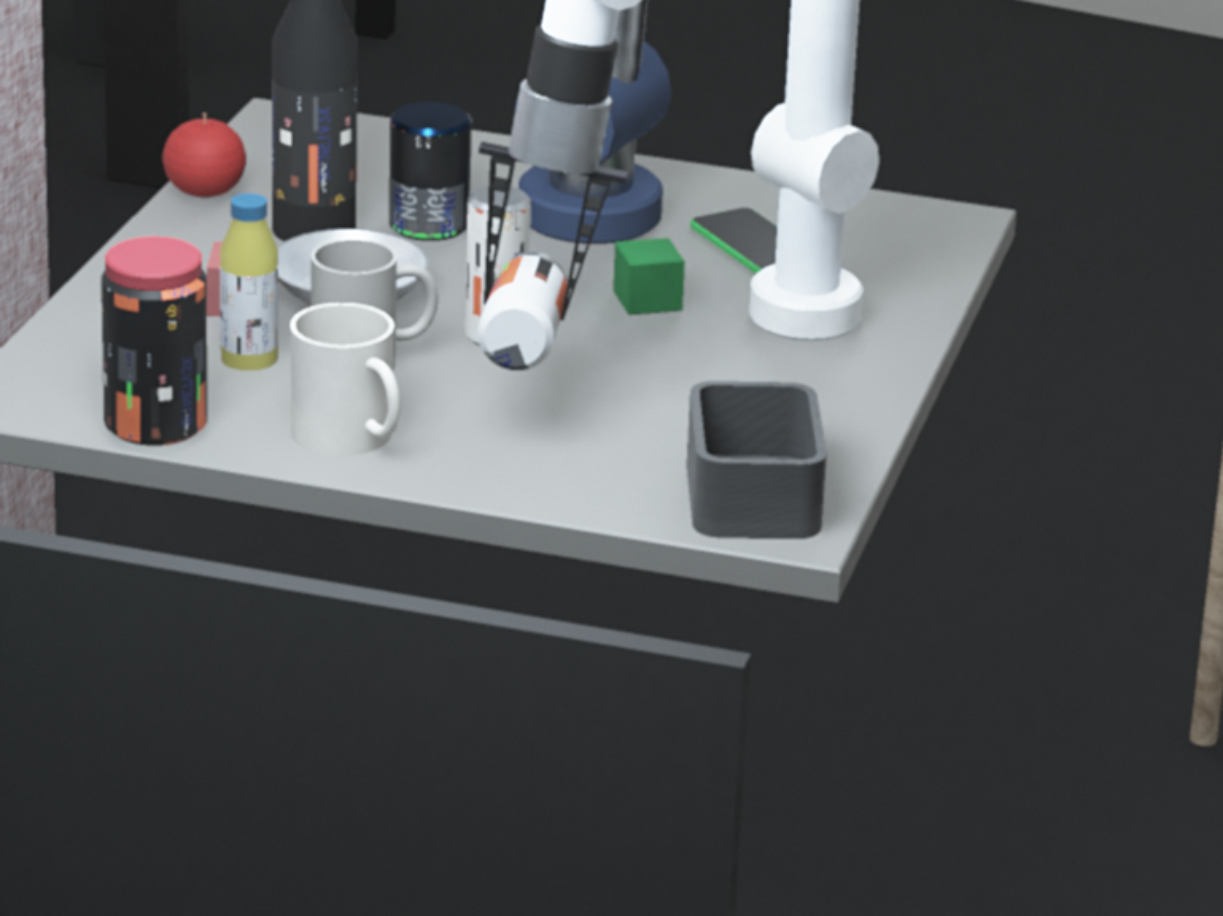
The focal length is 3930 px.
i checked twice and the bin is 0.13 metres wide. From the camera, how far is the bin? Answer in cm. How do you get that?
Real span ≈ 13.0 cm (given)
Edges: (687, 459), (826, 459)
Apparent span = 826 - 687 = 139 px
Distance from the camera = focal length × real span / apparent span = 3930 × 13.0 / 139 = 367.6 cm
